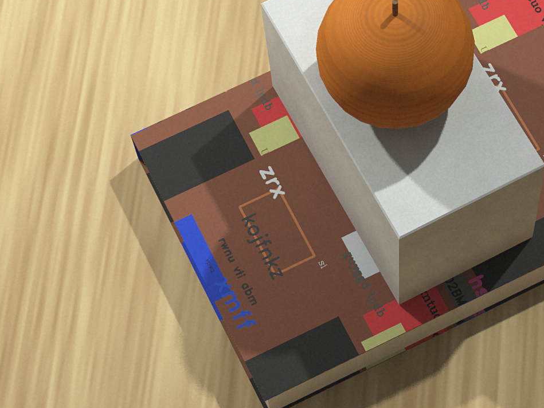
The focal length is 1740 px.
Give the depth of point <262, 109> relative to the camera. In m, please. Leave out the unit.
0.878
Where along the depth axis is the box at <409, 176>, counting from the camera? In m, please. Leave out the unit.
0.766
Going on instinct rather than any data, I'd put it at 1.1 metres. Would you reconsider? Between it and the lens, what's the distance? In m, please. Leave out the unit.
0.766
